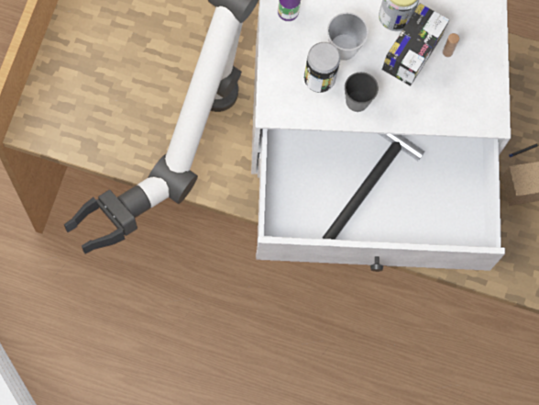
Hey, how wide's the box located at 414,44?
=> The box located at 414,44 measures 0.07 m across.
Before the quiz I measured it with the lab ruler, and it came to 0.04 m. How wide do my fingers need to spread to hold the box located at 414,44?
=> The box located at 414,44 has a width of 0.04 m.
